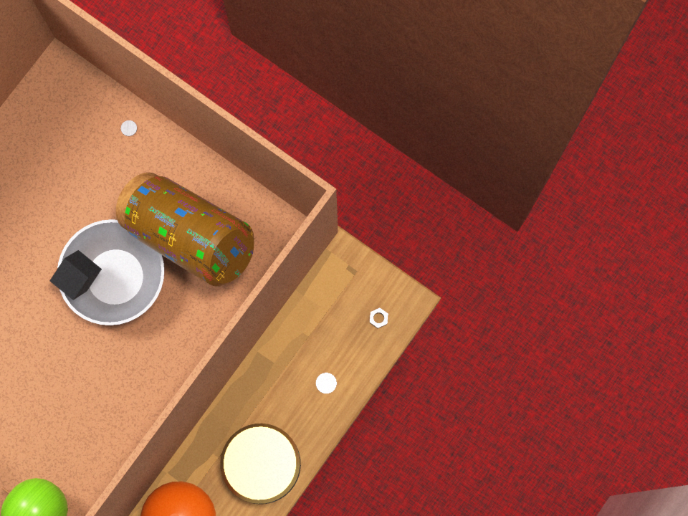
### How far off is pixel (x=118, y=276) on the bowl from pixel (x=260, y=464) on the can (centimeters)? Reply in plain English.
The direct distance between pixel (x=260, y=464) on the can and pixel (x=118, y=276) on the bowl works out to 26 cm.

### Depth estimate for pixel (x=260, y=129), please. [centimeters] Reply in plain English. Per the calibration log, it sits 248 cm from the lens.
The distance from the camera to pixel (x=260, y=129) is 248 cm.

